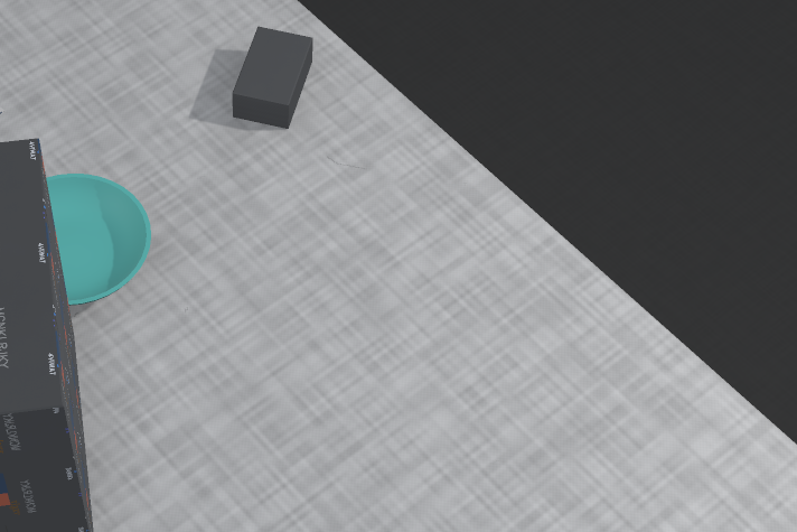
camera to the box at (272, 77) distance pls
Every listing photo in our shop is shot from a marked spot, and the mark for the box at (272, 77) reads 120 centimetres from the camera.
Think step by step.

Depth = 120.0 cm (from the question)
So the depth is 120.0 cm.
